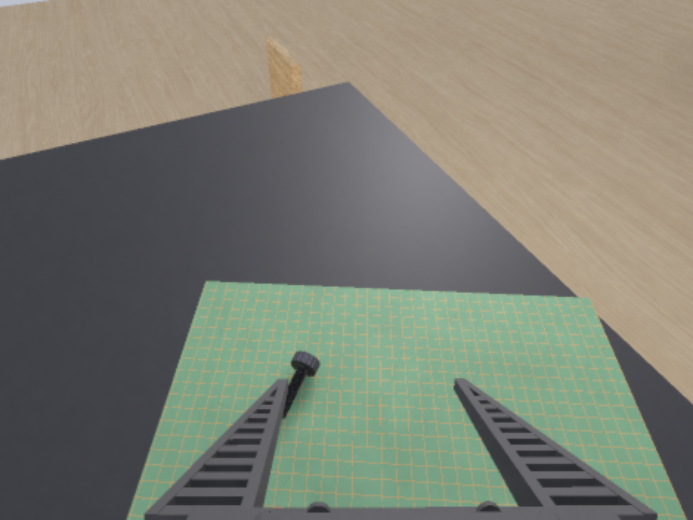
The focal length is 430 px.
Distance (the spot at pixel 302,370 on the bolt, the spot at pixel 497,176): 186.5 cm.
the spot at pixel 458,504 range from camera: 25.9 cm.
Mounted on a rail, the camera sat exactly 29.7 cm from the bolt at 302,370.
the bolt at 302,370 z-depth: 29.7 cm.
